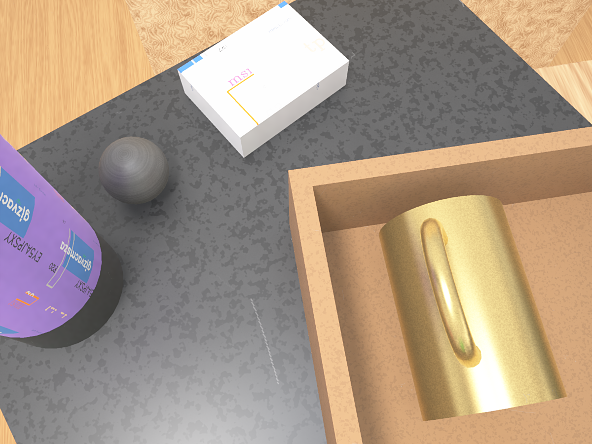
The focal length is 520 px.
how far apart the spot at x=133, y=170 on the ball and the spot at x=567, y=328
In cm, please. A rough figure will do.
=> 28cm.
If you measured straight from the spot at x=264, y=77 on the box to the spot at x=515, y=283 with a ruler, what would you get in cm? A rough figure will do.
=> 20cm.
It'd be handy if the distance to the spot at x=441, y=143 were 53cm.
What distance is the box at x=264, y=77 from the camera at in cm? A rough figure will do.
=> 35cm.
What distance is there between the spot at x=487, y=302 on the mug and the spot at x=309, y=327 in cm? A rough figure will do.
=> 10cm.
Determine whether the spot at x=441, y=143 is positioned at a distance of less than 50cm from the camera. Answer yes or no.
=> Yes.
